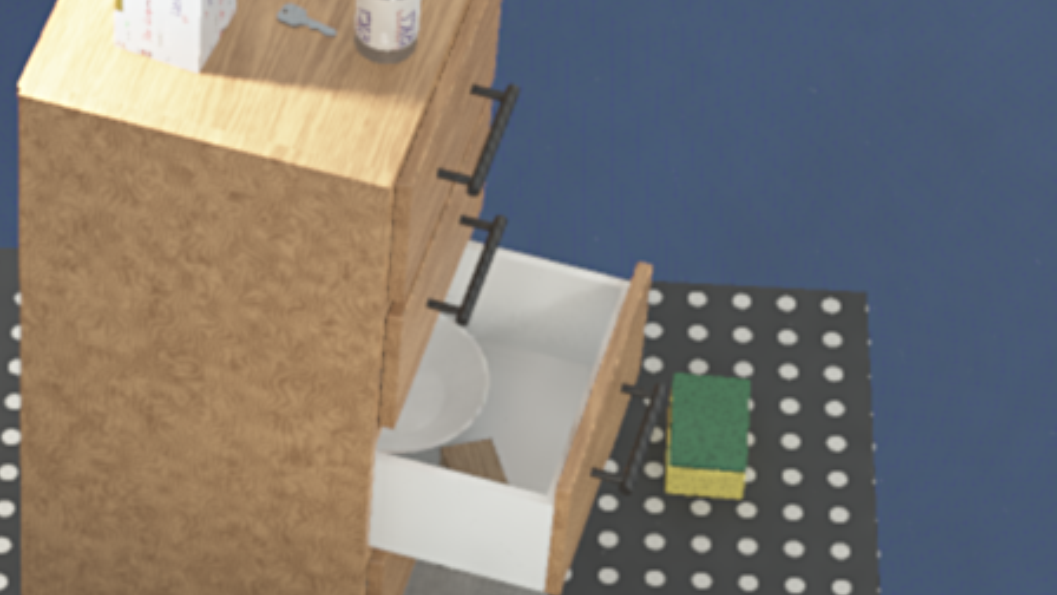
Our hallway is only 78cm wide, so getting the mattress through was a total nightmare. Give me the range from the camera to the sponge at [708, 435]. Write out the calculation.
Actual span ≈ 6.4 cm
Opposite edges: (668, 433), (745, 437)
Span in pixels = √((745 − 668)² + (437 − 433)²) = 77 px
Focal length ≈ 5360 px
Depth = focal length × actual span ÷ span in pixels = 5360 × 6.4 ÷ 77 = 445.5 cm
